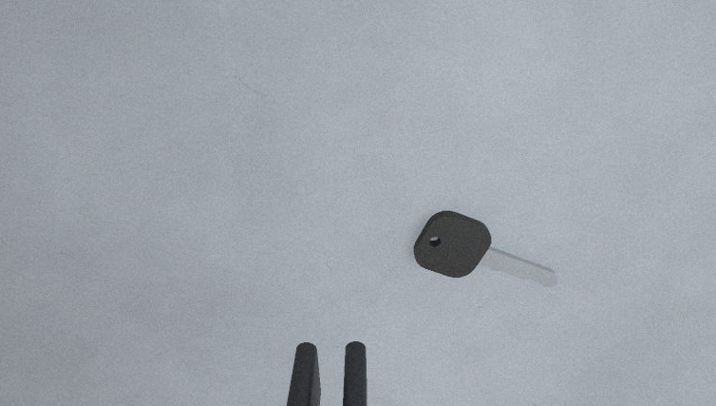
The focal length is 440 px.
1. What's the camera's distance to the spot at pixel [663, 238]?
That's 15.1 centimetres.
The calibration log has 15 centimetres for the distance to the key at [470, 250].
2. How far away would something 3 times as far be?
That would be 45 centimetres.
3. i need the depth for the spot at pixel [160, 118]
13 centimetres.
